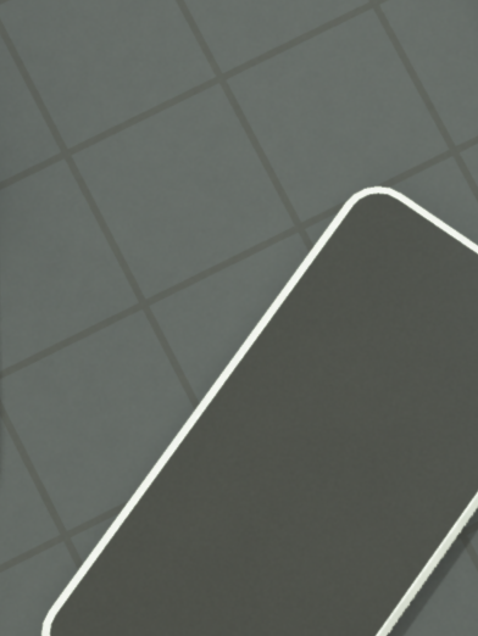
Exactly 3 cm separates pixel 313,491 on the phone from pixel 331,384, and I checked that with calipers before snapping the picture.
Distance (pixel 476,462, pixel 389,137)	10 cm.
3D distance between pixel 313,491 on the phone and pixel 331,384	3 cm.
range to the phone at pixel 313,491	96 cm.
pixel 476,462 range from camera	97 cm.
